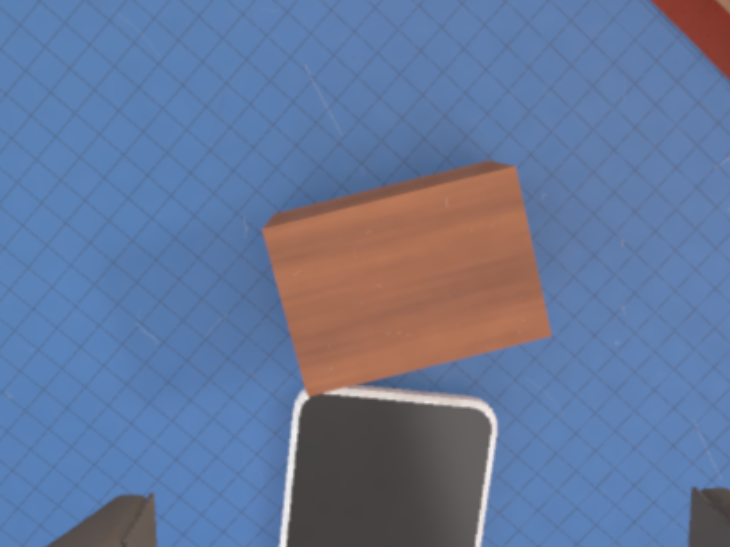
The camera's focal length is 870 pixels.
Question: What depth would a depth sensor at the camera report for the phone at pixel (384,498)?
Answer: About 302 millimetres.

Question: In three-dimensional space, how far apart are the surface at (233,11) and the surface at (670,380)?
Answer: About 197 millimetres.

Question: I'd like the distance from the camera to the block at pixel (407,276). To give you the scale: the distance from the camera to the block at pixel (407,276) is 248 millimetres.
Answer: 248 millimetres.

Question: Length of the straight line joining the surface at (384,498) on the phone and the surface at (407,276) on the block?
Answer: About 92 millimetres.

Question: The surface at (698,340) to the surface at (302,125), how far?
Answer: About 156 millimetres.

